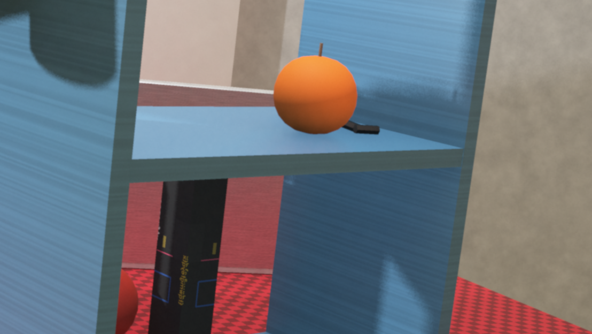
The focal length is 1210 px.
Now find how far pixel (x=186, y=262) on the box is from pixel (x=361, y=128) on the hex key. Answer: ~0.202 m
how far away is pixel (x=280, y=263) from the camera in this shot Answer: ~1.09 m
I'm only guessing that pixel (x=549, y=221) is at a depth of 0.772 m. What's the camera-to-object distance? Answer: ~3.549 m
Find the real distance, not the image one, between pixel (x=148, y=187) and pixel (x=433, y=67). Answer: ~0.429 m
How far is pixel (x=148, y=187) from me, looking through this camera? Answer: ~1.277 m
